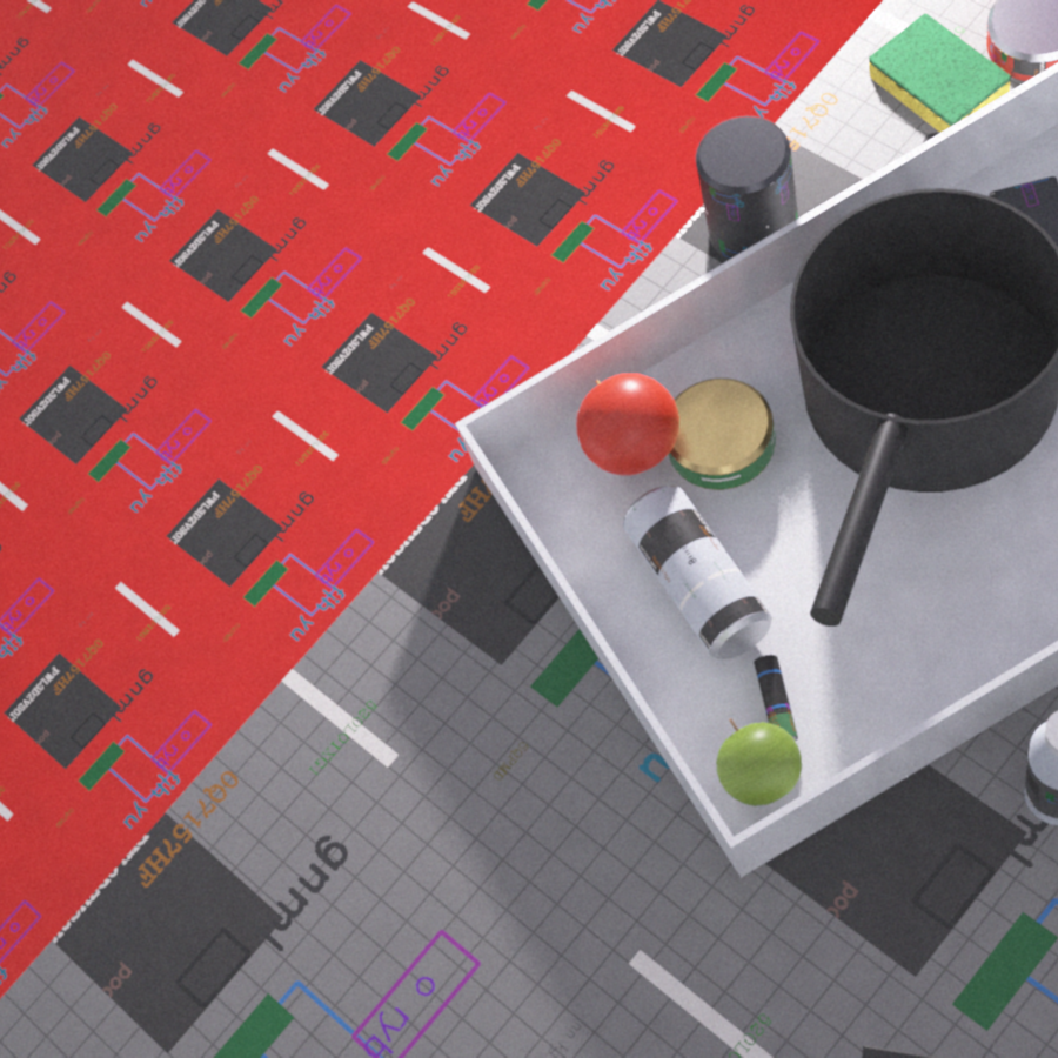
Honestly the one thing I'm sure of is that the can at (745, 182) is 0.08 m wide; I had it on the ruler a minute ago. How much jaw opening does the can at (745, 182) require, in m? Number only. 0.08
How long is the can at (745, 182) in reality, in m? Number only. 0.11
